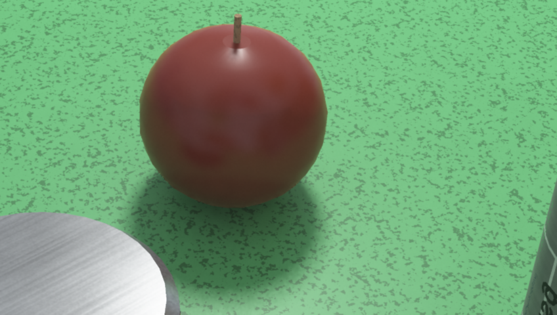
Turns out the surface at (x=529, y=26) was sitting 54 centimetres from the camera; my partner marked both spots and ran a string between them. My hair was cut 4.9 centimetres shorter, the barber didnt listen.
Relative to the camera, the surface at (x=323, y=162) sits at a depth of 44.7 centimetres.
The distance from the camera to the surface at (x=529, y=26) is 54 centimetres.
